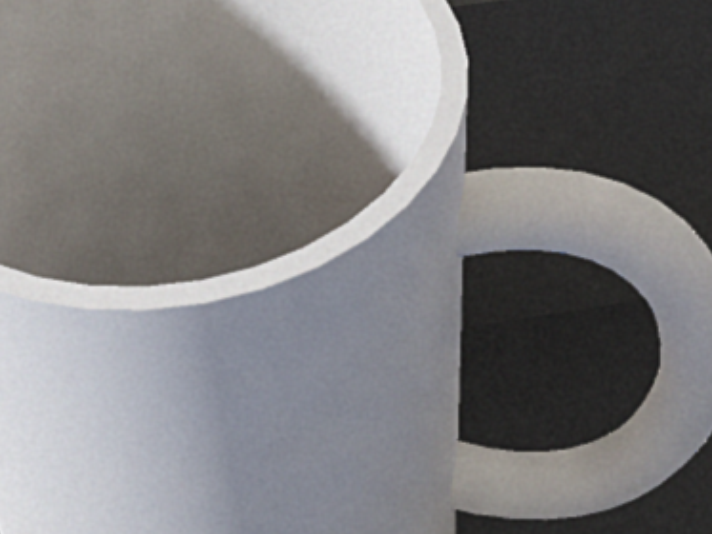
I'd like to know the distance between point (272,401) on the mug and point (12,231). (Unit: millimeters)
Around 68 mm.
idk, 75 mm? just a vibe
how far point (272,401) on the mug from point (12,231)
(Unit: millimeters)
Around 68 mm.
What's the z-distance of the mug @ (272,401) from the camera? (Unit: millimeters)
Around 175 mm.
